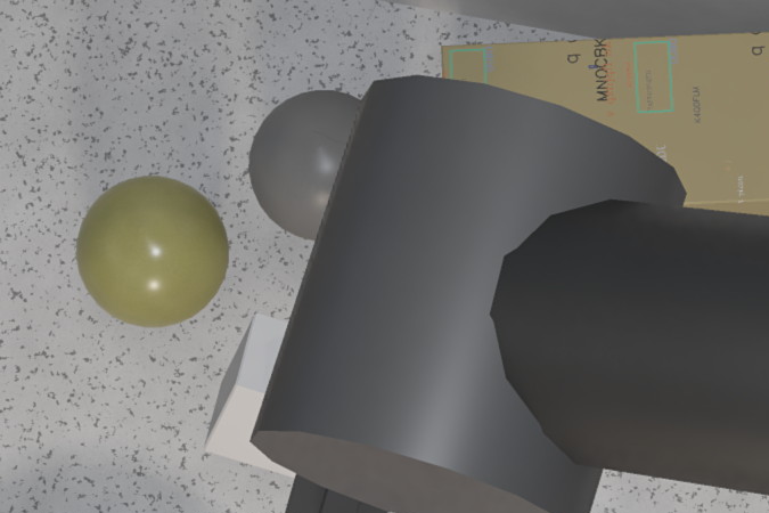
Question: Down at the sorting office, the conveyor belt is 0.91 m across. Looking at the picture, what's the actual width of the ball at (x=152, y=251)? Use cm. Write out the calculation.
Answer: Depth: about 138.3 cm
Endpoints: (76, 251), (228, 251)
Size in the image = 228 - 76 = 152 px
Focal length: about 3190 px
Actual size = depth * size in the image / focal length = 138.3 * 152 / 3190 = 6.6 cm
